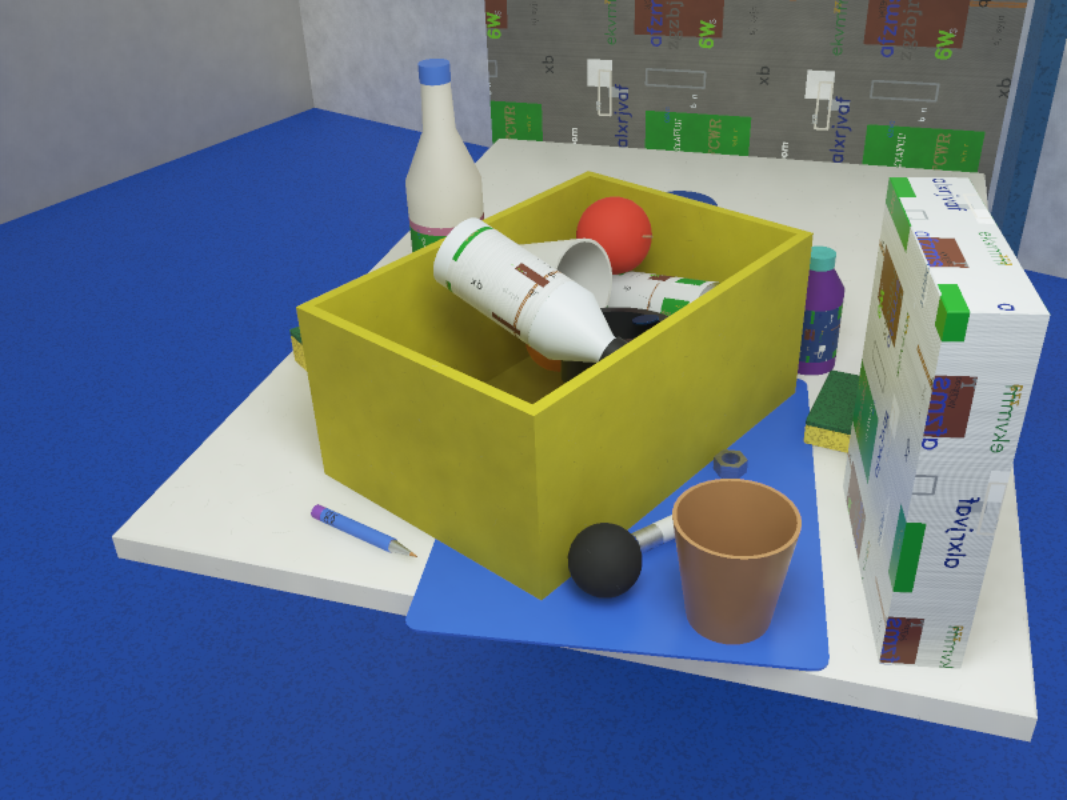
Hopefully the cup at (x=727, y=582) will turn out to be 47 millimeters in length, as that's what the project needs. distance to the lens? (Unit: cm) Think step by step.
Physical size ≈ 11.7 cm
Opposite edges: (731, 478), (753, 639)
Size in the image = sqrt((753 - 731)^2 + (639 - 478)^2) = 162 px
Focal length ≈ 1080 px
Depth = focal length * physical size / size in the image = 1080 * 11.7 / 162 = 78.0 cm
